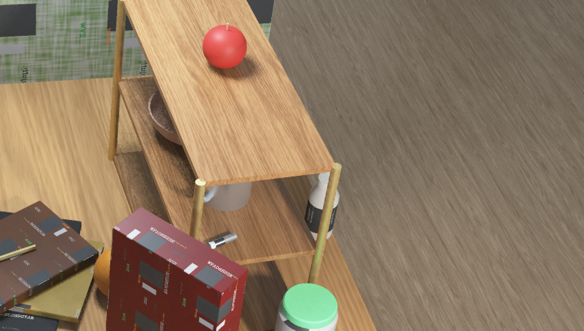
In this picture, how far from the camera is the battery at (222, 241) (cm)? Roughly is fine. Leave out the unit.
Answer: 180
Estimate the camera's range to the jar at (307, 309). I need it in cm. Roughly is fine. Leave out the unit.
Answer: 179
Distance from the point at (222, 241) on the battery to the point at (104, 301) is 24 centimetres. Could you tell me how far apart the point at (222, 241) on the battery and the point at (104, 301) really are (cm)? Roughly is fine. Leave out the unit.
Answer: 24
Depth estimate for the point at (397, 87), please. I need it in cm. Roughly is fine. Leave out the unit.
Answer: 366
